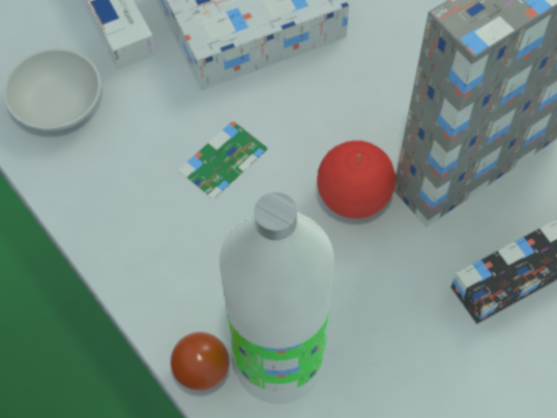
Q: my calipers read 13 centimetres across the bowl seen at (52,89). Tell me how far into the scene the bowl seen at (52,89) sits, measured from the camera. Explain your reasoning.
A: Actual size = 13.0 cm (given)
Edge pixels: (4, 90), (99, 90)
Size in pixels = 99 - 4 = 95 px
Focal length ≈ 980 px
Distance from the camera = focal length × actual size / size in pixels = 980 × 13.0 / 95 = 134.1 cm
